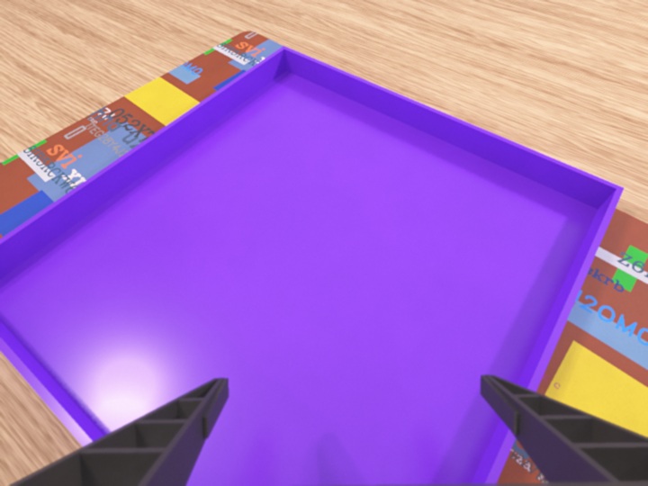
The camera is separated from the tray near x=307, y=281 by 224 mm.
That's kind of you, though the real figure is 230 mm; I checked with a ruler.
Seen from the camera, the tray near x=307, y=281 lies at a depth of 230 mm.
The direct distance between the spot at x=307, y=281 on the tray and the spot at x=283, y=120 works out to 149 mm.
